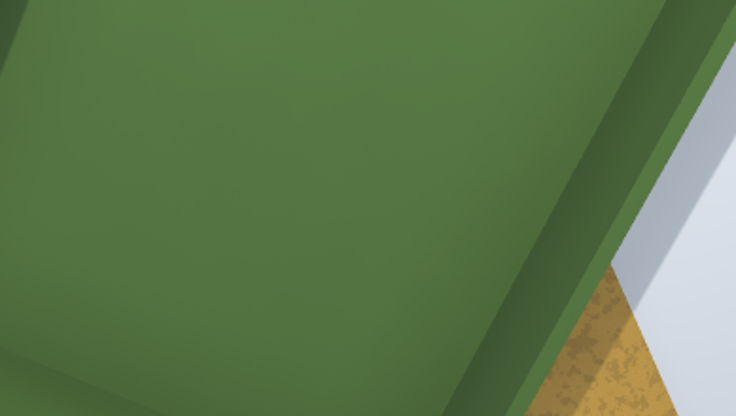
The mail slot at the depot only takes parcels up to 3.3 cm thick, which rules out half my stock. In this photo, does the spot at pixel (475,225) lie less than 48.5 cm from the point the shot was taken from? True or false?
true
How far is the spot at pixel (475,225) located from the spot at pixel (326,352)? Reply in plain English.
~6.5 cm
